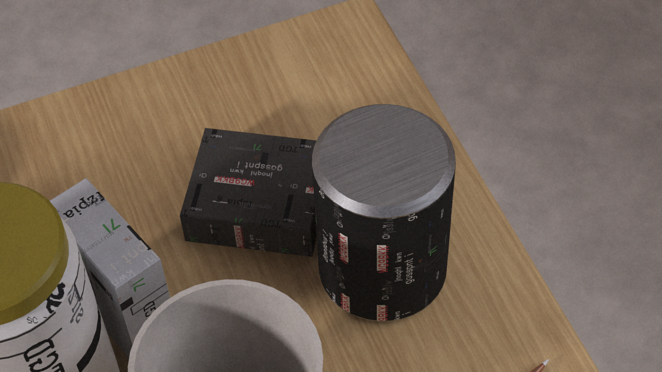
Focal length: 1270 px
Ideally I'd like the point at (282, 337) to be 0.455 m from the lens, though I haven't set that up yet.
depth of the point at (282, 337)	0.634 m
